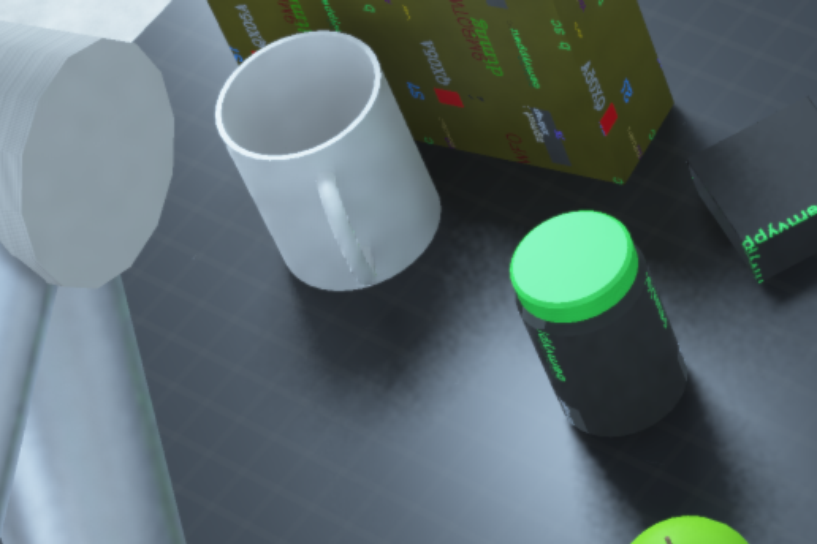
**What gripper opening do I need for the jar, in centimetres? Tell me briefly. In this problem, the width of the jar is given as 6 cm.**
The jar has a width of 6 cm.

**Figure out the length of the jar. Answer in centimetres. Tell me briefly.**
The span of the jar along its longest direction is 11 cm.

